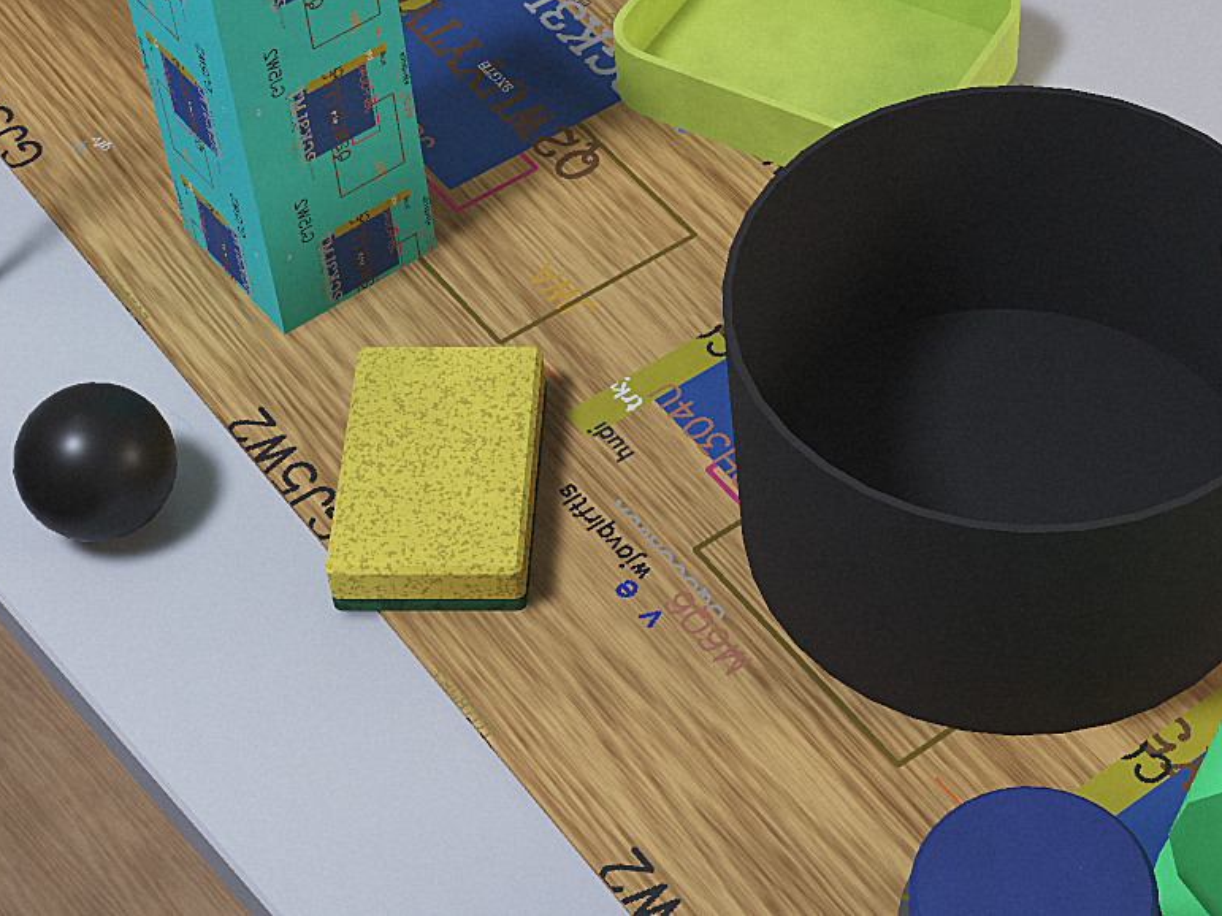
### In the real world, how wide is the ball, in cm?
5.5 cm

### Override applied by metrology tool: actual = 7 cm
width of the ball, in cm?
7 cm

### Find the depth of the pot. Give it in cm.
133.6 cm

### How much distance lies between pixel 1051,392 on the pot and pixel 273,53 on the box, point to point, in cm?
39 cm

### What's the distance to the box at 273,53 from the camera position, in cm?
125.7 cm

